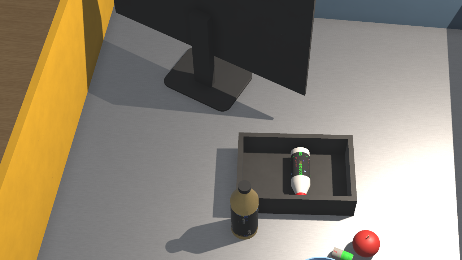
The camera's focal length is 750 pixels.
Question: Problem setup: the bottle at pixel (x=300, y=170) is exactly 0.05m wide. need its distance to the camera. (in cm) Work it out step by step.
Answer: Actual size ≈ 5.0 cm (as stated)
Edge pixels: (291, 171), (309, 171)
Apparent size = 309 - 291 = 18 px
Depth = focal length · actual size / apparent size = 750 · 5.0 / 18 = 208.3 cm
